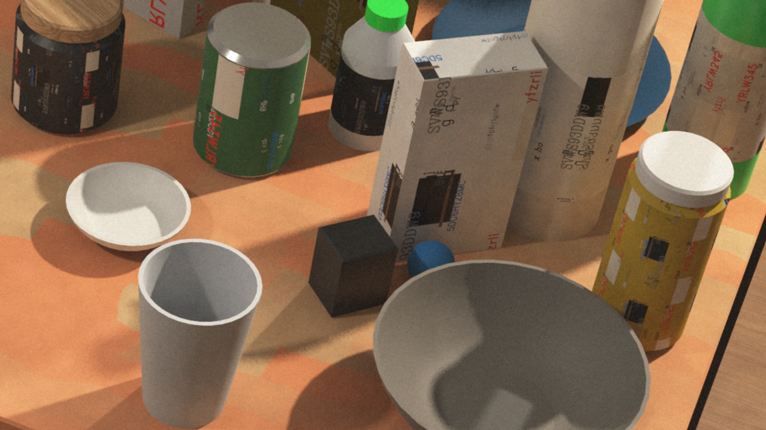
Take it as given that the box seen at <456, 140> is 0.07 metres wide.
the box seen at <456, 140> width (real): 0.07 metres
